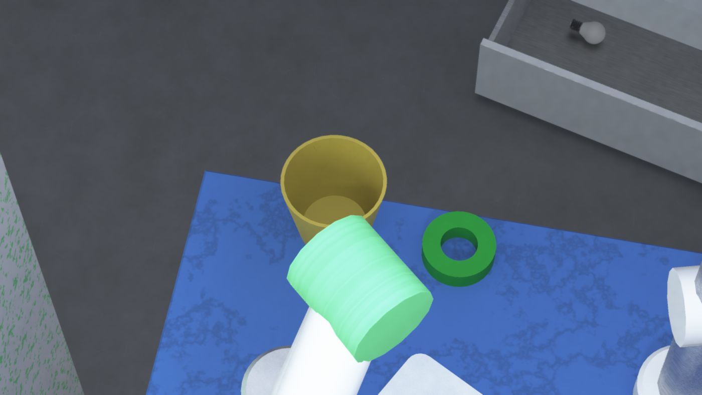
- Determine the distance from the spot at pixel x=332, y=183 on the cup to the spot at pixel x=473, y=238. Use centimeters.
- 13 cm
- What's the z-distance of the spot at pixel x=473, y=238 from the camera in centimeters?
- 156 cm
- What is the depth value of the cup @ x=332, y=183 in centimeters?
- 157 cm
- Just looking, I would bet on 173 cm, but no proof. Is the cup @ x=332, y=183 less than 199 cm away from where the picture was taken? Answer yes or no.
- yes
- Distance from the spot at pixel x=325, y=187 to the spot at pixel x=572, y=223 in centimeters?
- 102 cm
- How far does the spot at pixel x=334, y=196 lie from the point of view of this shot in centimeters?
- 159 cm
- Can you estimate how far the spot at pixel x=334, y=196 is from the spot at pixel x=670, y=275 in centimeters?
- 36 cm
